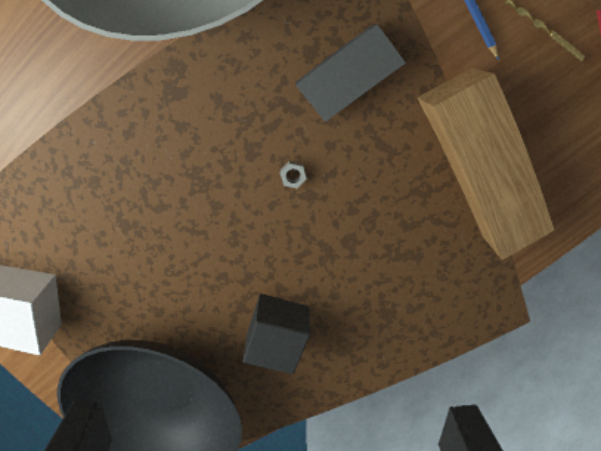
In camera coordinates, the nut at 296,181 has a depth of 0.324 metres.
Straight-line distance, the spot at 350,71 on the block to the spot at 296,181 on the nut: 0.085 metres.
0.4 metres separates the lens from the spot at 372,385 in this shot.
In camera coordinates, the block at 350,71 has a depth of 0.278 metres.
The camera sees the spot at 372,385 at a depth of 0.4 metres.
